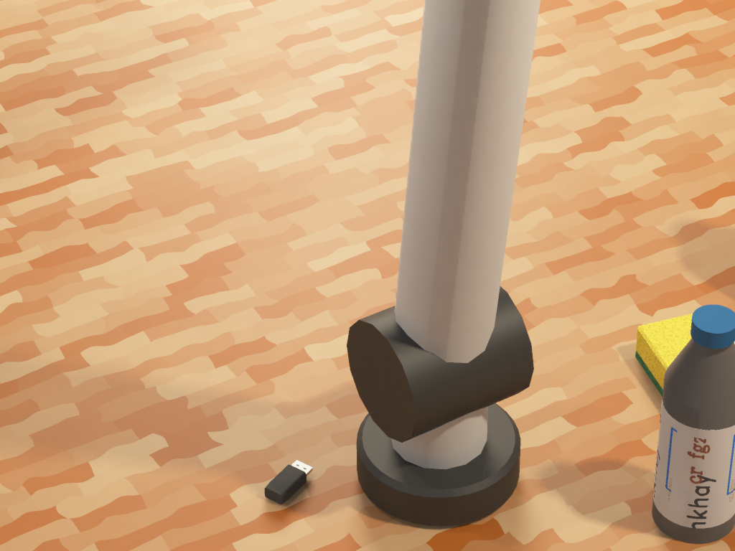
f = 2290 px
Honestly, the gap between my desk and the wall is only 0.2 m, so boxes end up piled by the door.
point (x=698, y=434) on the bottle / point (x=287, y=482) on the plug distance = 0.3 m
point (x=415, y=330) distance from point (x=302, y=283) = 0.3 m
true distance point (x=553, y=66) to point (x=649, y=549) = 0.6 m
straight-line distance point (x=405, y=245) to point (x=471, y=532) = 0.2 m
